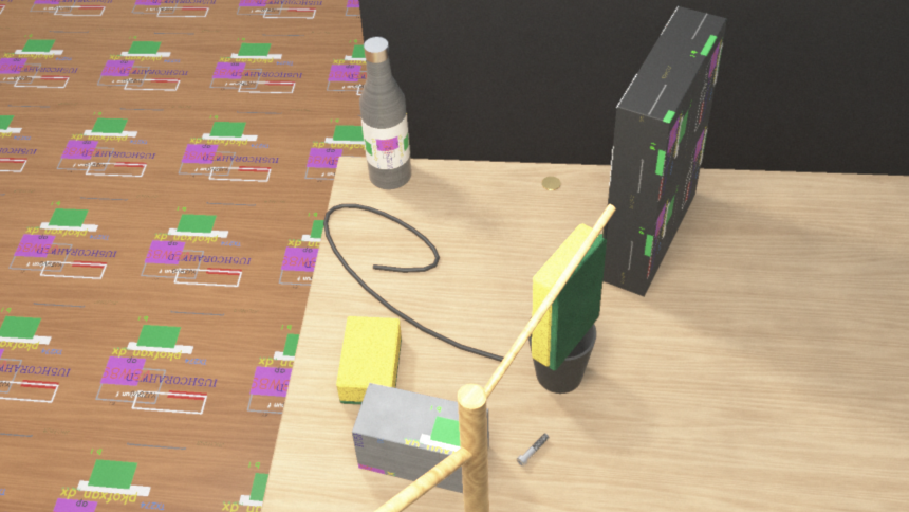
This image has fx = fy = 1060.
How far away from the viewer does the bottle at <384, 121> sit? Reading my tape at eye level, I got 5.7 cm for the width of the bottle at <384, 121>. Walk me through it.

True size ≈ 5.7 cm, as given
Opposite edges: (360, 115), (404, 111)
Size in pixels = √((404 - 360)² + (115 - 111)²) = 44 px
Depth = focal length × true size / size in pixels = 1060 × 5.7 / 44 = 137.3 cm
